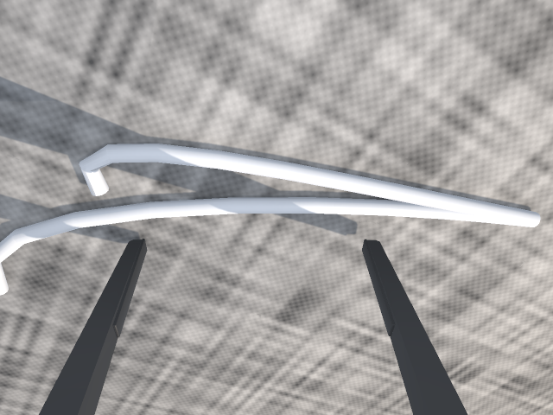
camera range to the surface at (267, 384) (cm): 17.7
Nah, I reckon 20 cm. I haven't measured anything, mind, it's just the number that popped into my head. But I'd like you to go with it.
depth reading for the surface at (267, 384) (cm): 17.7
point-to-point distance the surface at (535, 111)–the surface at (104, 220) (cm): 12.1
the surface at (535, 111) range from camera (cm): 10.9
